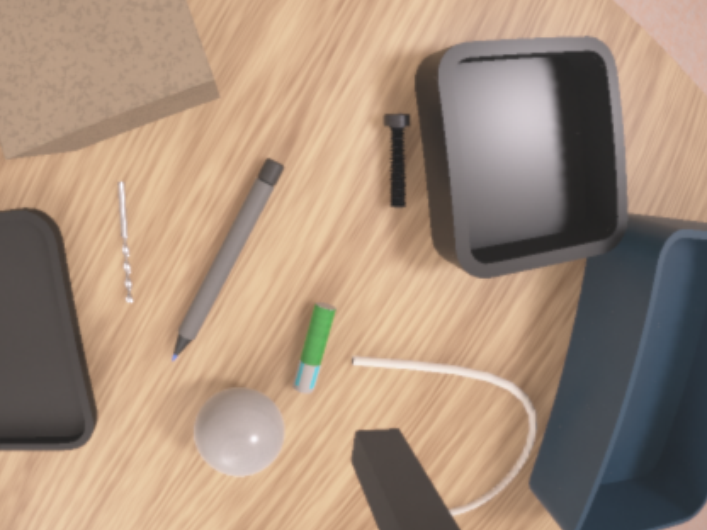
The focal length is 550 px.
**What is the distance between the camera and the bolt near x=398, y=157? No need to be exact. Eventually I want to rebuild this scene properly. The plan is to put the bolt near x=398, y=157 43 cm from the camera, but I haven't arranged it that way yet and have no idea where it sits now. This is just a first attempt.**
25 cm.

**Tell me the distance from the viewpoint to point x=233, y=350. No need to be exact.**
26 cm.

